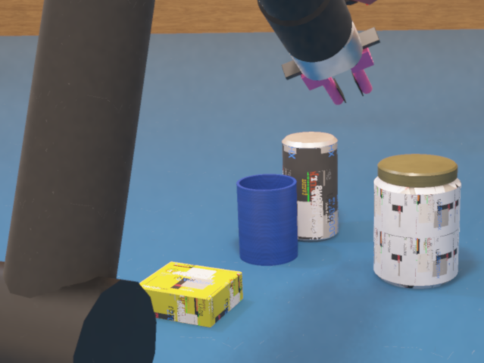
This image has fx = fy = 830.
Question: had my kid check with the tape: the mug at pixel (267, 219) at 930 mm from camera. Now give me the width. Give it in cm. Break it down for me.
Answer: Depth = 93.0 cm (as stated)
Endpoints: (238, 220), (297, 219)
Span in pixels = sqrt((297 - 238)^2 + (220 - 219)^2) = 59 px
Physical span = depth * span in pixels / focal length = 93.0 * 59 / 830 = 6.6 cm
